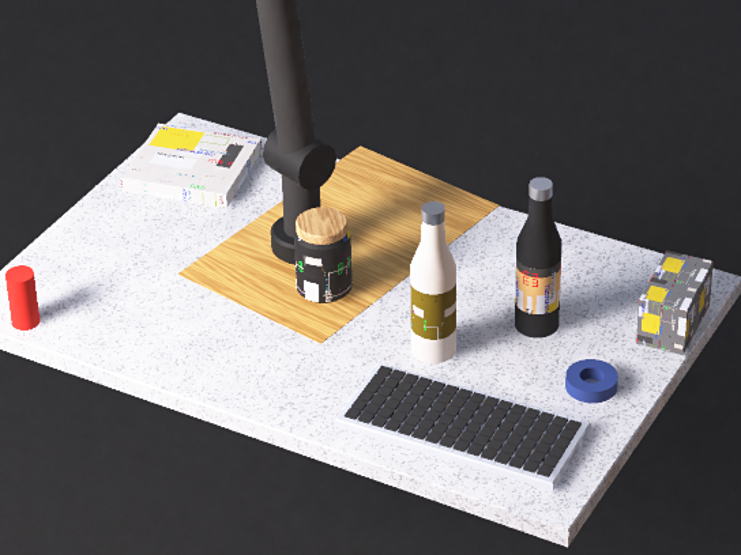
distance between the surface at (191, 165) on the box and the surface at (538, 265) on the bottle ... 63 cm
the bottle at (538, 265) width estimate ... 6 cm
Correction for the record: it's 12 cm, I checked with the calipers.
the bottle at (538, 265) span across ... 12 cm
